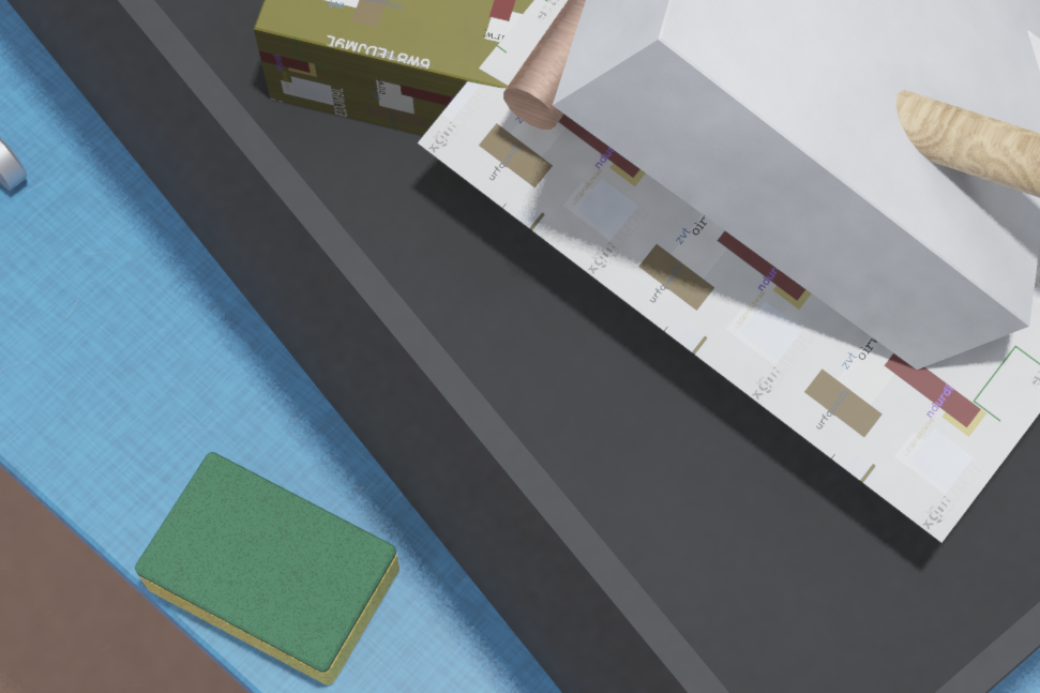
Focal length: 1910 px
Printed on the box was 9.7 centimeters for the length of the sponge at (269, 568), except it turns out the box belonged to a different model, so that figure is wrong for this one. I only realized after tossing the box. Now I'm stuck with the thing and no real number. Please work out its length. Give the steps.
Distance ≈ 82.6 cm
Opposite edges: (168, 513), (370, 620)
Size in the image = √((370 − 168)² + (620 − 513)²) = 229 px
Physical size = distance × size in the image ÷ focal length = 82.6 × 229 ÷ 1910 = 9.9 cm
